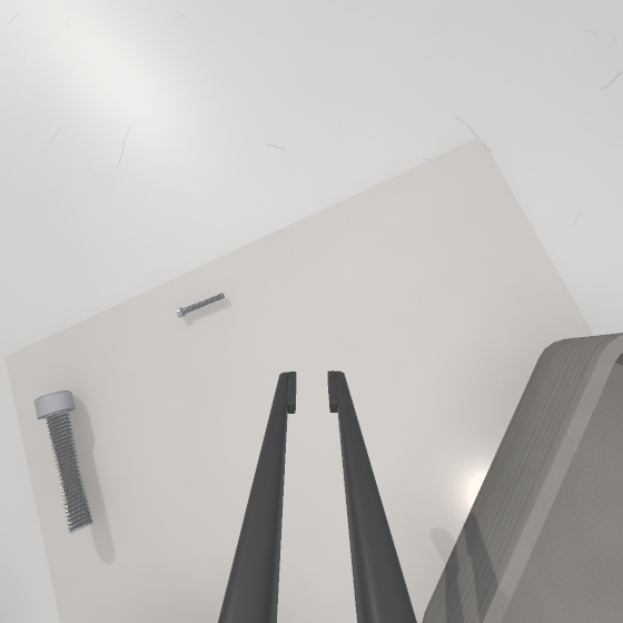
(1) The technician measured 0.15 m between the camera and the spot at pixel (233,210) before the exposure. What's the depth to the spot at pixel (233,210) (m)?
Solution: 0.15 m
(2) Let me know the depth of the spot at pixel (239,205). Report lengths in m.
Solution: 0.15 m
